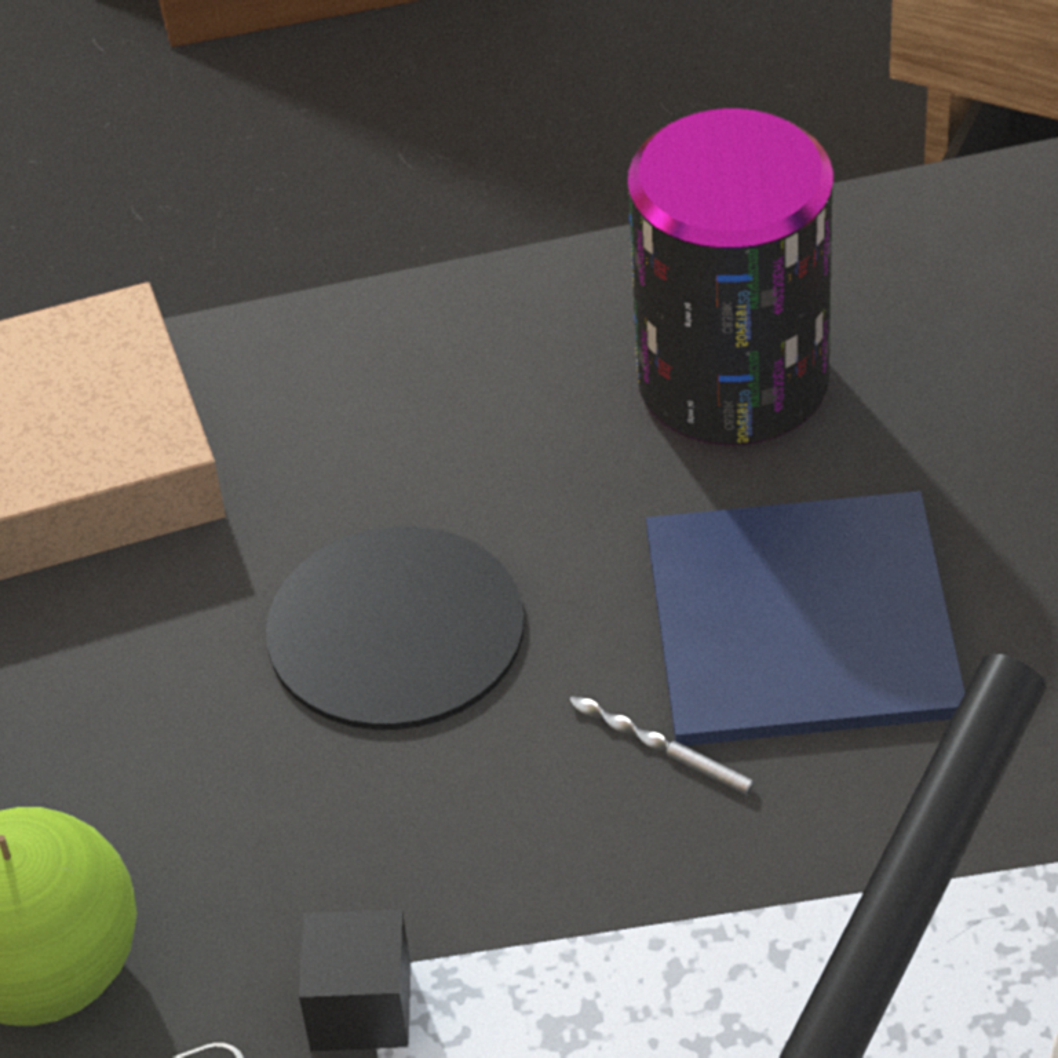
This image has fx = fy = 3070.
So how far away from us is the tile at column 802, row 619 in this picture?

110cm.

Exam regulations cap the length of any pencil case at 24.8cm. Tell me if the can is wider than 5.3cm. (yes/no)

Yes.

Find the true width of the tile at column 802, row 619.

10.2cm.

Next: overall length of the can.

12.6cm.

